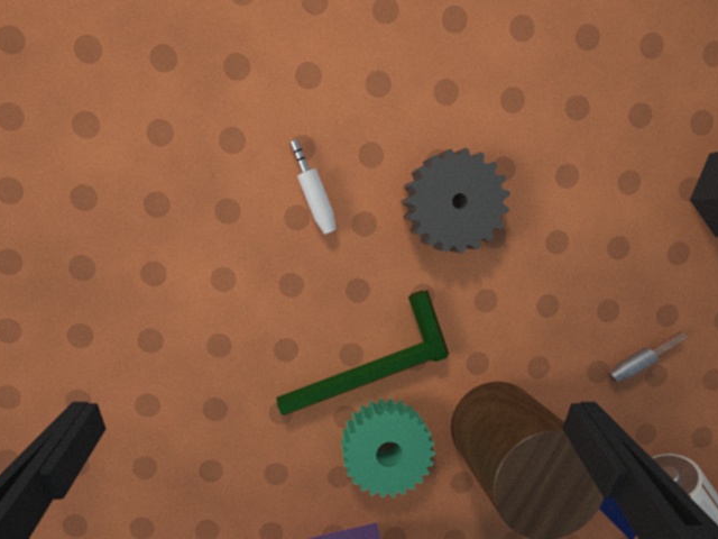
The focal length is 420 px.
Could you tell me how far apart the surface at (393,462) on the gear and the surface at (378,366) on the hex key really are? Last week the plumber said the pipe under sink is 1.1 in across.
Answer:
About 1.7 in, straight-line.
